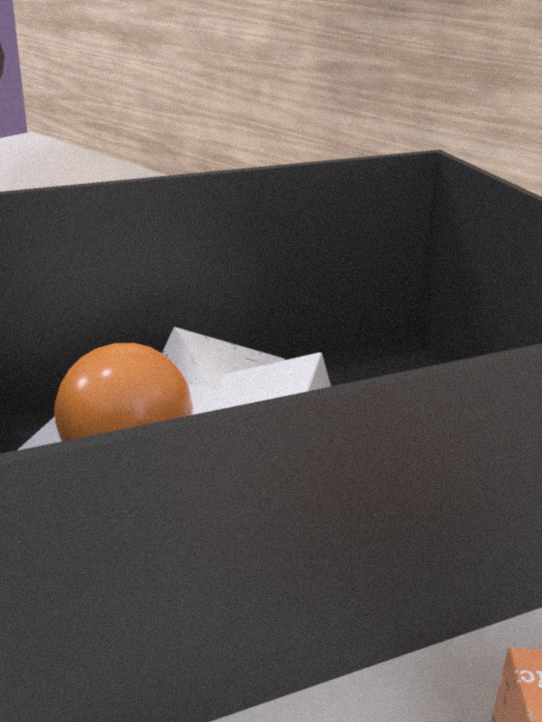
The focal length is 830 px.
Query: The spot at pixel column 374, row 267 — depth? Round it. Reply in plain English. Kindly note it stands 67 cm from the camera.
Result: I'll go with the given 67 cm.
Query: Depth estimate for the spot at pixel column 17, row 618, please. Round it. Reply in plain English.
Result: The depth is 32 cm.
